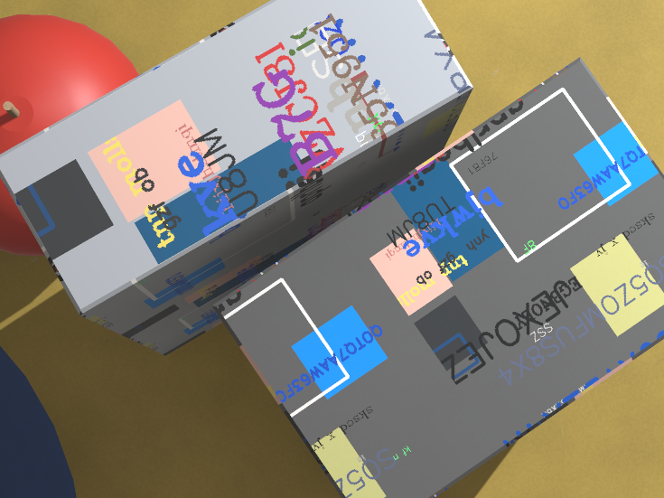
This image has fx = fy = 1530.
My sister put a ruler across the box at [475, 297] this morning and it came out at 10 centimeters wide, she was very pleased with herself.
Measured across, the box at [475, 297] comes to 10 centimeters.
